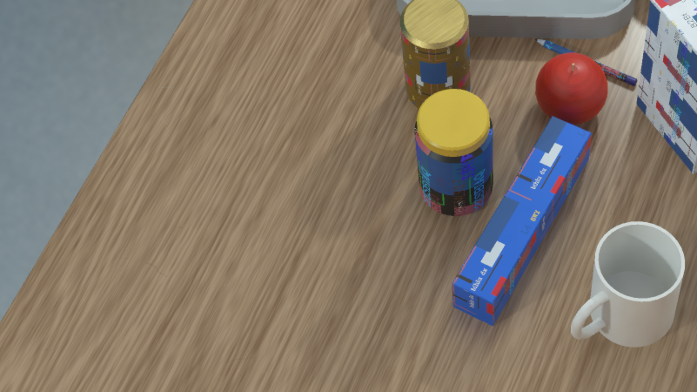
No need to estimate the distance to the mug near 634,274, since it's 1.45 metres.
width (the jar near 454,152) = 0.07 metres
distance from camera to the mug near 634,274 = 1.45 metres
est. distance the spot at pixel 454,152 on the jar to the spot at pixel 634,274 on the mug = 0.21 metres
